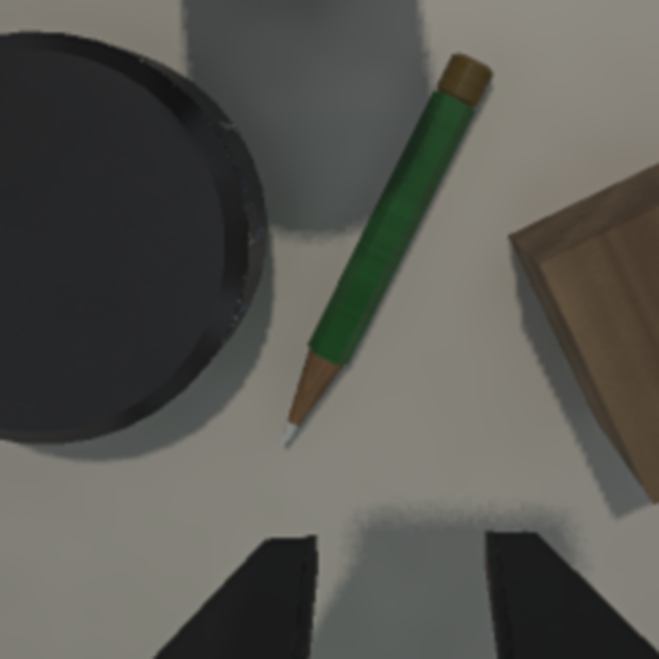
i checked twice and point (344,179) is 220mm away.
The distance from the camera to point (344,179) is 220mm.
